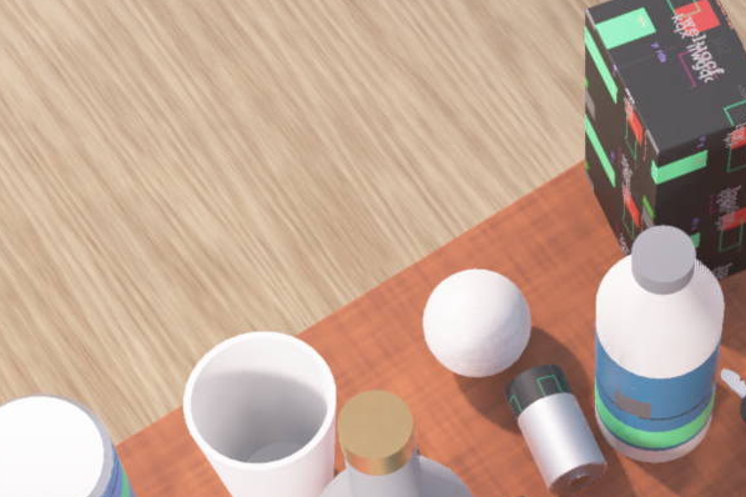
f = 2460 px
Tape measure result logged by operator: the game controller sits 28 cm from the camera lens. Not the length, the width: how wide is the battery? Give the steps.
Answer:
Distance from the camera: about 127.4 cm
Edge pixels: (526, 442), (583, 416)
Size in pixels = sqrt((583 - 526)^2 + (442 - 416)^2) = 63 px
True size = distance from the camera * size in pixels / focal length = 127.4 * 63 / 2460 = 3.3 cm
